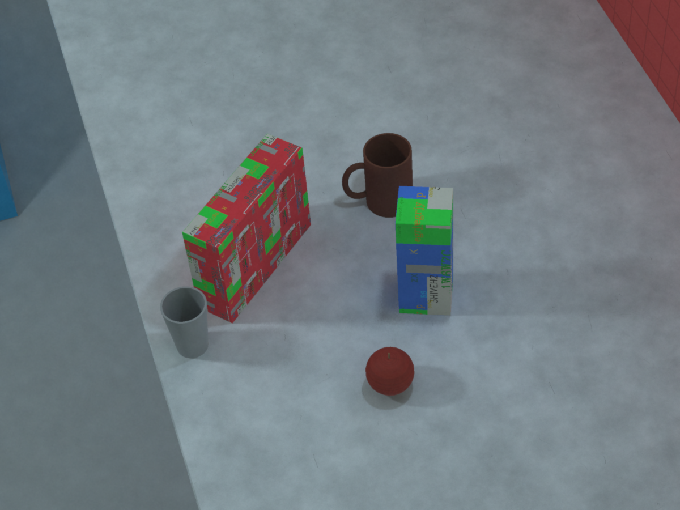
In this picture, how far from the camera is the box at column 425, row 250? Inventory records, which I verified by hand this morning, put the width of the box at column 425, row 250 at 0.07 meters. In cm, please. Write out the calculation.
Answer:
Actual size = 7.0 cm (as stated)
Edge pixels: (396, 250), (453, 250)
Size in the image = 453 - 396 = 57 px
Focal length: about 1480 px
Depth = focal length * actual size / size in the image = 1480 * 7.0 / 57 = 181.8 cm
